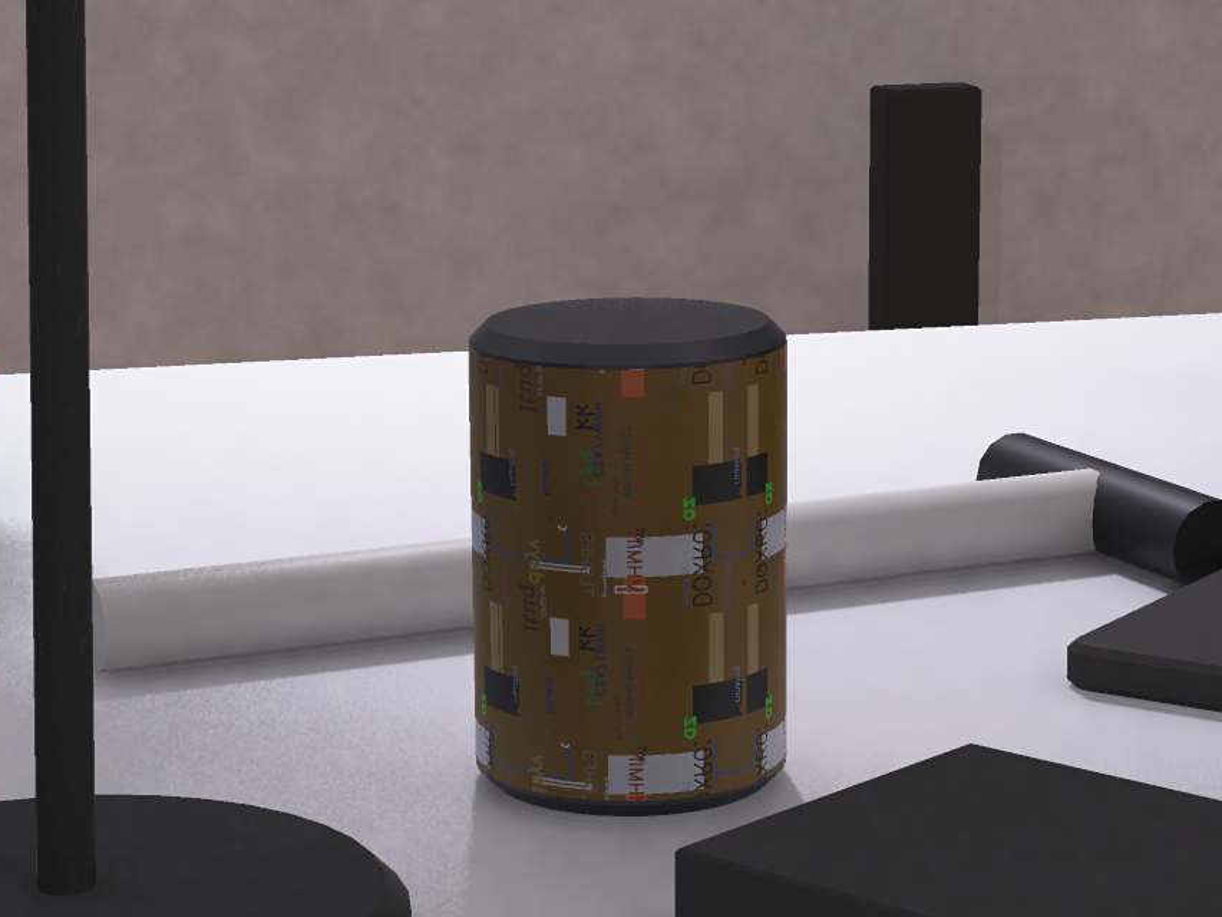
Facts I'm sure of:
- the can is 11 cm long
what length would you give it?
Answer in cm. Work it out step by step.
Actual span ≈ 11.0 cm (given)
So the length is 11.0 cm.
